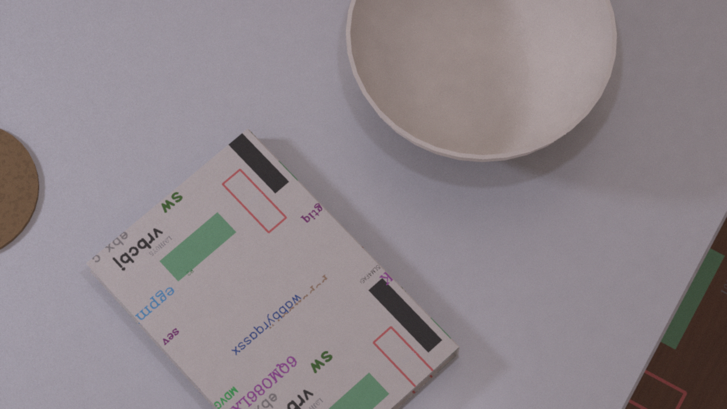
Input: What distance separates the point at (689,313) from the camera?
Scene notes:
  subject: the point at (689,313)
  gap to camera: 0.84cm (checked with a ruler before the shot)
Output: 0.84cm can't be right. It looks like about 203.1cm.
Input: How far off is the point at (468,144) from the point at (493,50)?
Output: 8.1cm
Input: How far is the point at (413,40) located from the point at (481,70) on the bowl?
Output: 5.4cm
